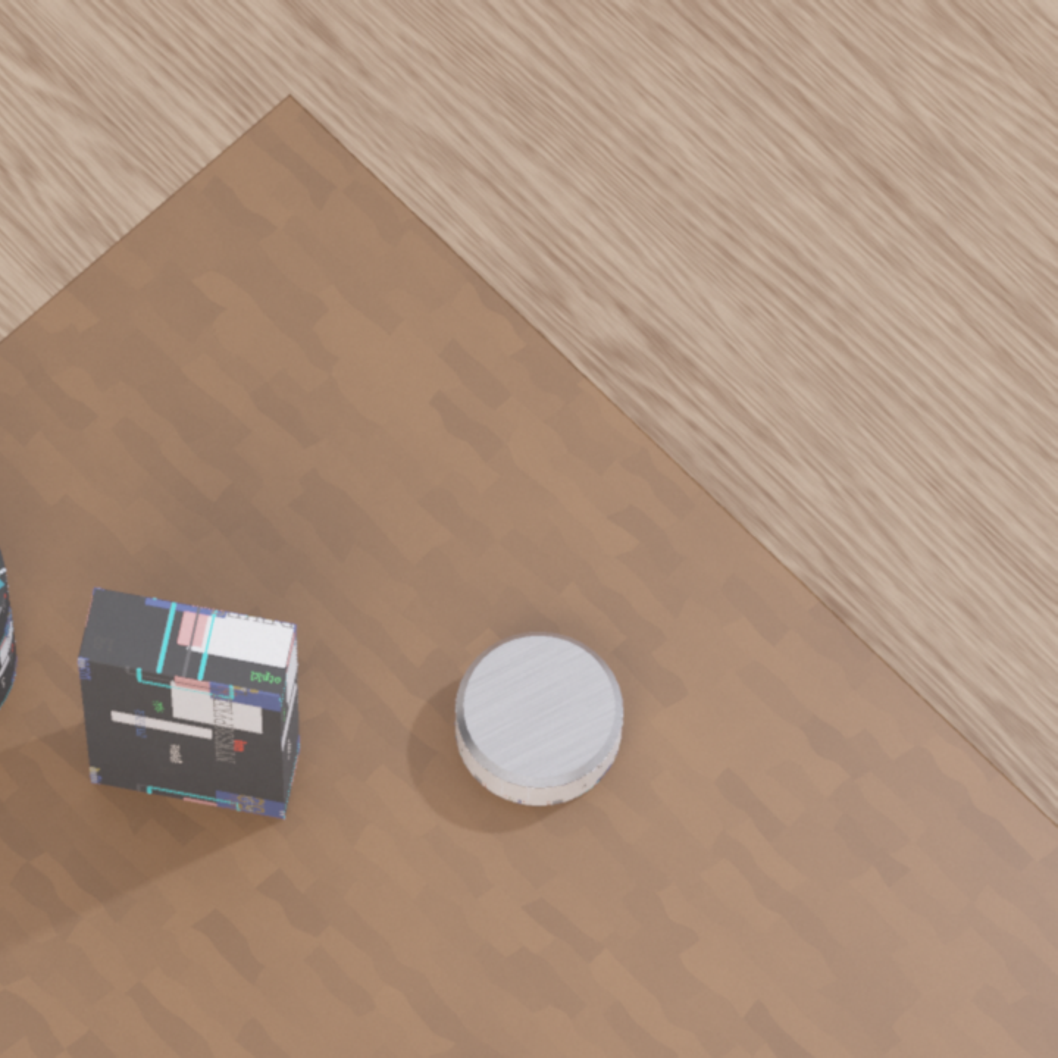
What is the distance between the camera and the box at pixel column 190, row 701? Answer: 3.46 meters
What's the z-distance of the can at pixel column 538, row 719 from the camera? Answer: 3.57 meters
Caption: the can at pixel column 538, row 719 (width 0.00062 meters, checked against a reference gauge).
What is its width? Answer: It looks closer to 0.08 meters, so I'd double-check that 0.00062 meters.
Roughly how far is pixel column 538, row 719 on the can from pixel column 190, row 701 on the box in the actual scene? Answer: 0.21 meters
